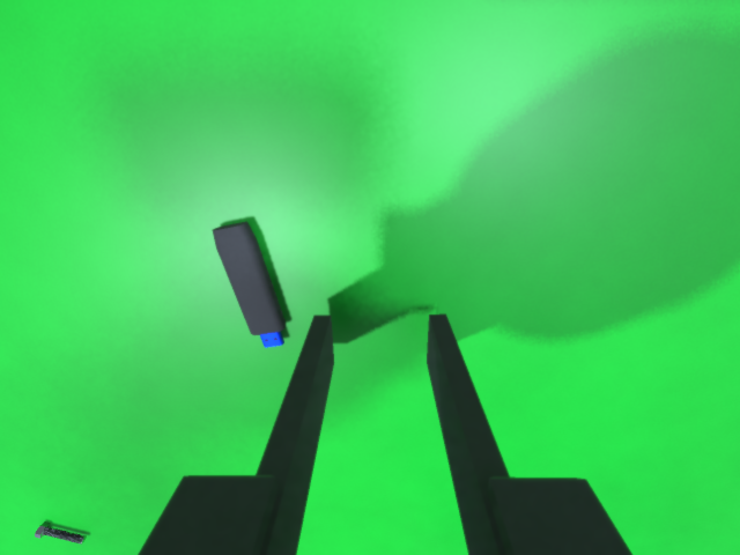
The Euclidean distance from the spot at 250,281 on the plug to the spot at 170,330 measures 4.6 centimeters.
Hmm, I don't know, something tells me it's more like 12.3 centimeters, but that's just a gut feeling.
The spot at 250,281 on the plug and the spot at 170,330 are 4.6 centimeters apart.
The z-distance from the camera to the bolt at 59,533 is 18.9 centimeters.
